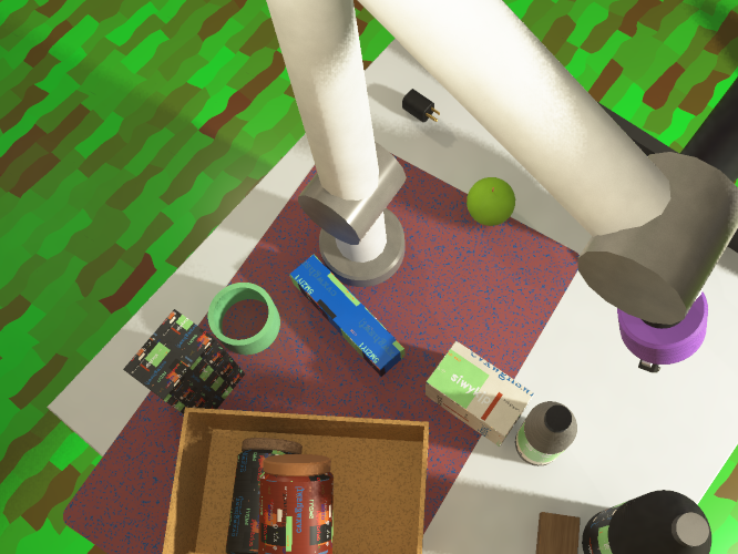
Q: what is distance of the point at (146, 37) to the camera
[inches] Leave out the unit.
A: 96.2
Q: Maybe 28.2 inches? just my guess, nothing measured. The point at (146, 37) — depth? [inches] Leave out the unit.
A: 96.2
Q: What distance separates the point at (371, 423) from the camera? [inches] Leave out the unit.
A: 38.1
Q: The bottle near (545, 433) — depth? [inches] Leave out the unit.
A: 36
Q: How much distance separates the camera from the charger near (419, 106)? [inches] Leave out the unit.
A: 48
